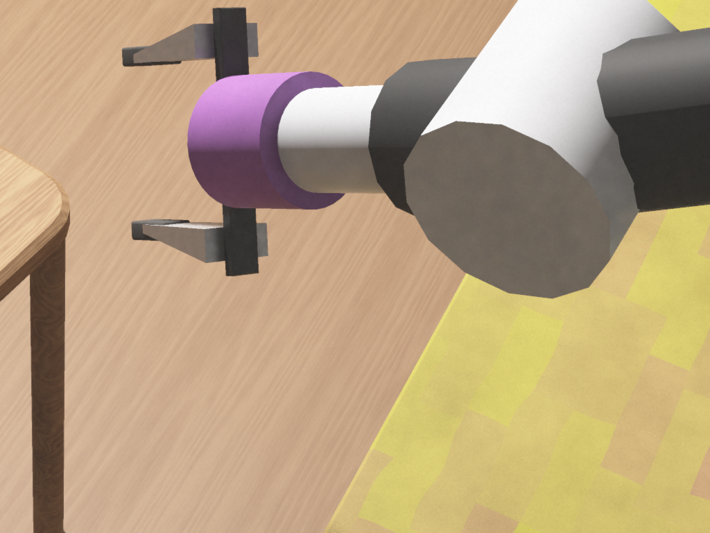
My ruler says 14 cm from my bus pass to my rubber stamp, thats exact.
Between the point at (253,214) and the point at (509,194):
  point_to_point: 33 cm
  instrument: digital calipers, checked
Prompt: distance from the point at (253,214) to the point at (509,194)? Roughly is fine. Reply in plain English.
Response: The segment joining the point at (253,214) and the point at (509,194) has a length of 33 cm.

